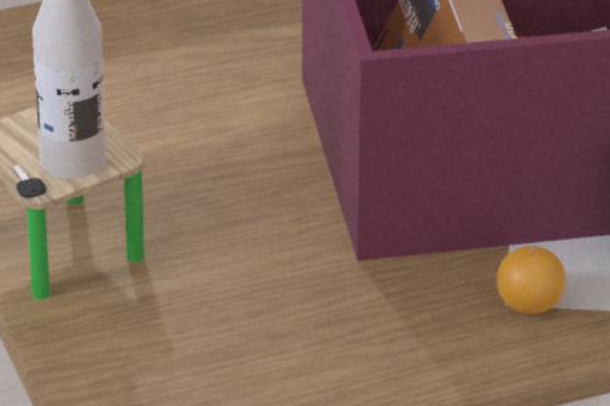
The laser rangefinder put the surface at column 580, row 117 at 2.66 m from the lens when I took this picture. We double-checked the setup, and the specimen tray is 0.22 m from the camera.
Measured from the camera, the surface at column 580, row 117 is 2.66 m away.
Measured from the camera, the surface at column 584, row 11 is 2.92 m away.
